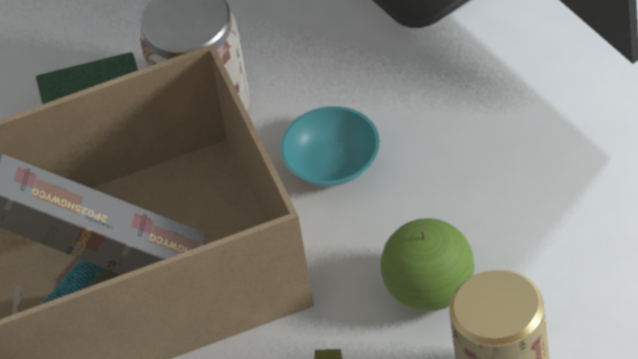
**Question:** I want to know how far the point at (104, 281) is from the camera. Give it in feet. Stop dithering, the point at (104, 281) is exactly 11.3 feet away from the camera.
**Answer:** 11.3 feet

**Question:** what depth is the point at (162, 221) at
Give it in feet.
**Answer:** 11.1 feet

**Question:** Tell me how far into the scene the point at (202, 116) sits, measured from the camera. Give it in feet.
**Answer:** 11.5 feet

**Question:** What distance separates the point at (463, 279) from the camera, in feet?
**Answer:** 11 feet

